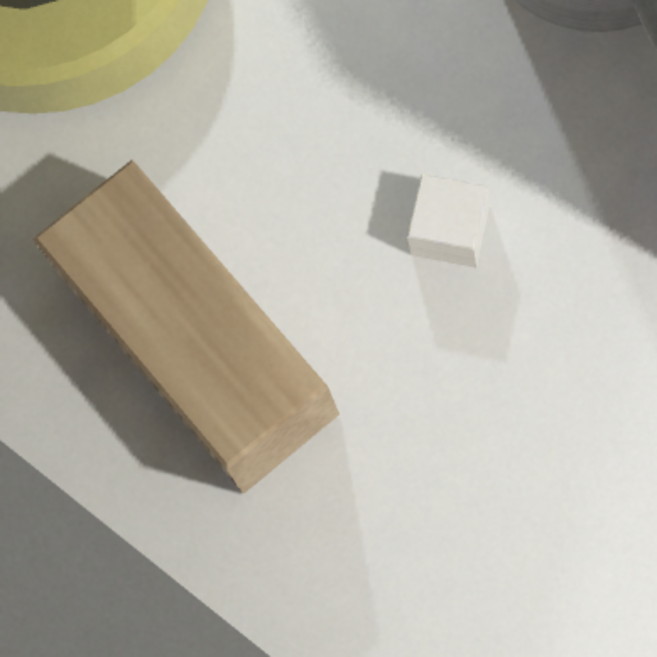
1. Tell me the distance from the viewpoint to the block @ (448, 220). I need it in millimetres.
I'd estimate 817 millimeters.
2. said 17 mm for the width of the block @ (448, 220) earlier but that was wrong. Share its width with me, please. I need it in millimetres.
Approximately 24 millimeters.
